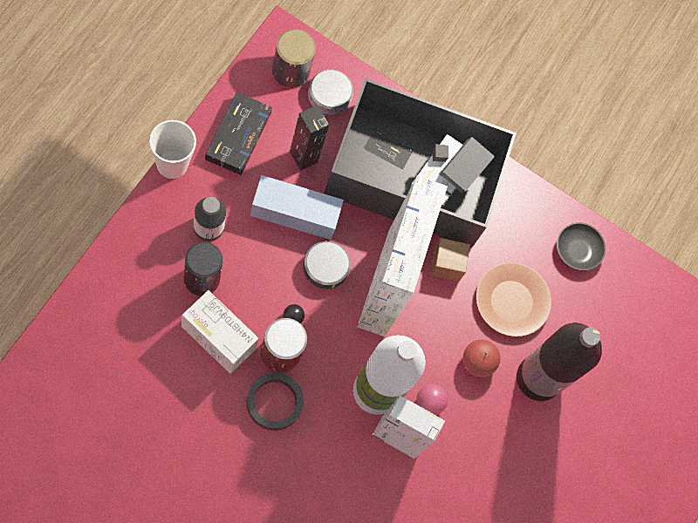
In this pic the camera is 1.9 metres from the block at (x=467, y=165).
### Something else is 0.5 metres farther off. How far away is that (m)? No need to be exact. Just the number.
2.4

